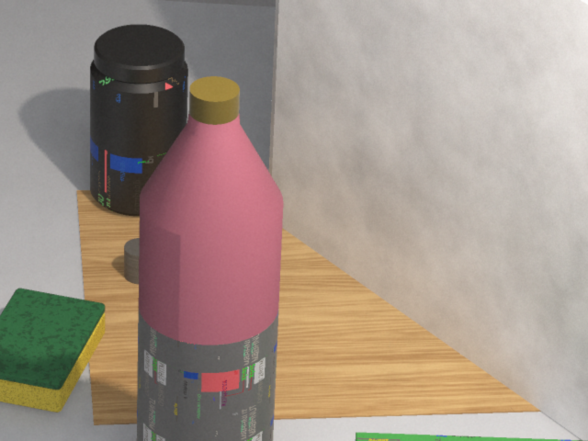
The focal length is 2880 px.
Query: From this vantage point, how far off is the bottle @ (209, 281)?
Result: About 174 centimeters.
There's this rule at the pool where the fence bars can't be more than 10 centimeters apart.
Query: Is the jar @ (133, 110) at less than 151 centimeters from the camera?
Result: No.
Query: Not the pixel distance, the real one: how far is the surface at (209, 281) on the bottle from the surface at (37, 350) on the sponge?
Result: About 27 centimeters.
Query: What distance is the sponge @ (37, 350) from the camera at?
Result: About 197 centimeters.
